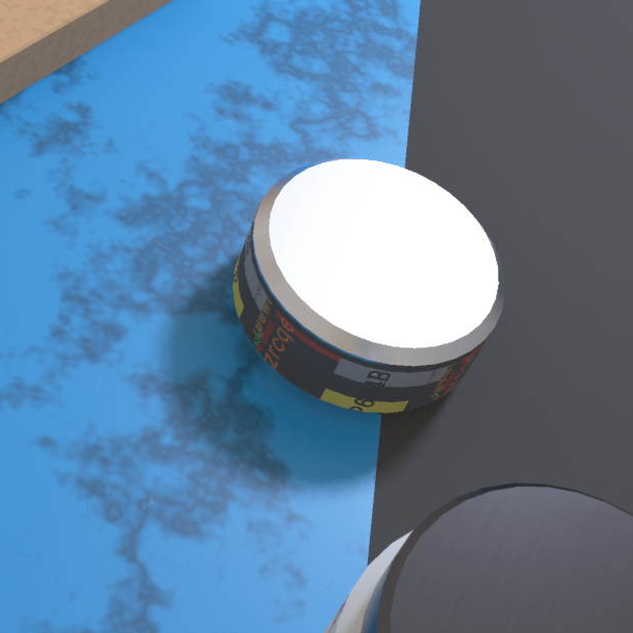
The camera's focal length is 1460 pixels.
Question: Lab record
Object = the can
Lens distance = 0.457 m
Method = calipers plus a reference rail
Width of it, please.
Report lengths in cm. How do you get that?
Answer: Distance = 45.7 cm, as given
Opposite edges: (250, 228), (483, 345)
Apparent size = sqrt((483 - 250)^2 + (345 - 228)^2) = 261 px
Actual size = distance * apparent size / focal length = 45.7 * 261 / 1460 = 8.2 cm
